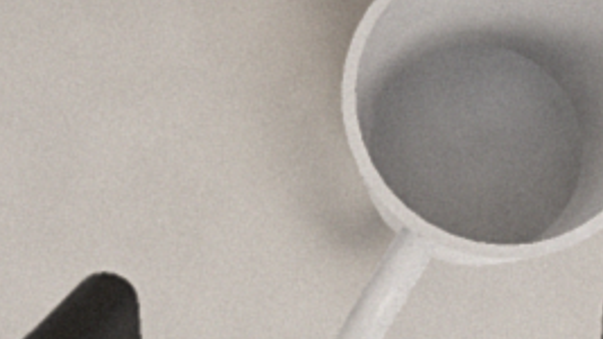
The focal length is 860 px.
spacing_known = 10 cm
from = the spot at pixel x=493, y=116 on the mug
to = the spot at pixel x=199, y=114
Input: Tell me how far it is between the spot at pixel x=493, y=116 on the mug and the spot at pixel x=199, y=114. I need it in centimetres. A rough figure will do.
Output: 10 cm
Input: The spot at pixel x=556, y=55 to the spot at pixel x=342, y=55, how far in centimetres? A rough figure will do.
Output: 8 cm
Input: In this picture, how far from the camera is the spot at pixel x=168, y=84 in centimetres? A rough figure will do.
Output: 31 cm
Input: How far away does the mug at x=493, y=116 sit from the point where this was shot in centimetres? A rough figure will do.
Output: 29 cm
